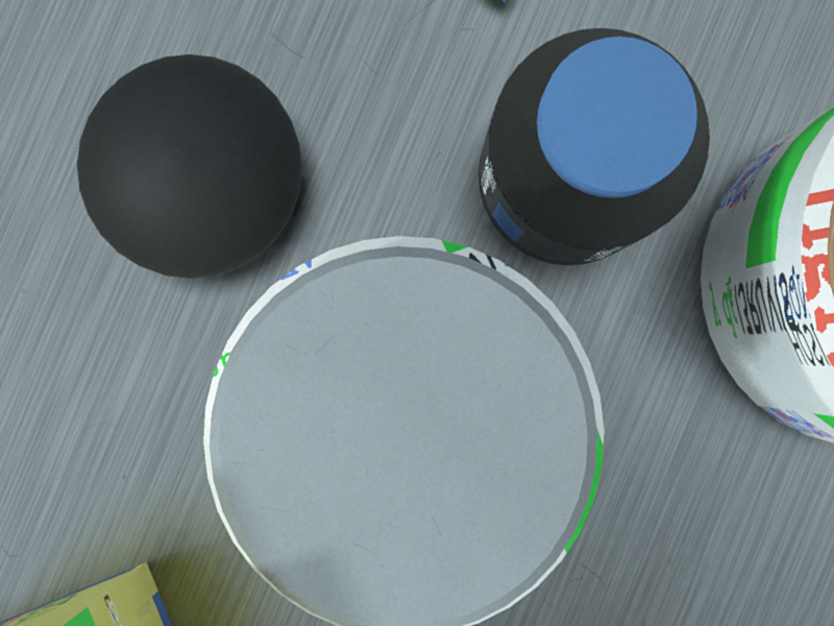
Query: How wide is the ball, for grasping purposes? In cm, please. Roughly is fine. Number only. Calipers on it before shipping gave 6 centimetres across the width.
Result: 6
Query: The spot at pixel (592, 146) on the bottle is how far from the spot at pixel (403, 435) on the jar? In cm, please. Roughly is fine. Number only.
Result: 8
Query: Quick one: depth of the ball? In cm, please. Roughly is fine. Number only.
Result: 47
